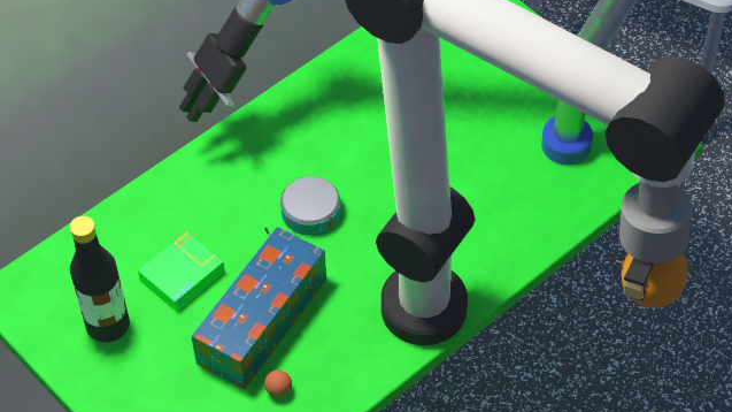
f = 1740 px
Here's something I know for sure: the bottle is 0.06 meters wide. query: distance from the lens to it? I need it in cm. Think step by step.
Physical size = 6.0 cm, as given
Opposite edges: (74, 284), (117, 273)
Apparent size = sqrt((117 - 74)^2 + (284 - 273)^2) = 44 px
Distance from the camera = focal length * physical size / apparent size = 1740 * 6.0 / 44 = 237.3 cm
